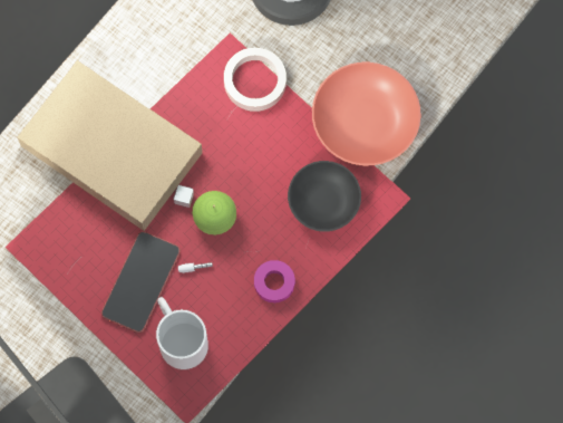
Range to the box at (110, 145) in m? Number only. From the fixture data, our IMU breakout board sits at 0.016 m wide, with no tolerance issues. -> 2.71
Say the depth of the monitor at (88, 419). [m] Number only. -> 2.63
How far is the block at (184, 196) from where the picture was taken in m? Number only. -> 2.71
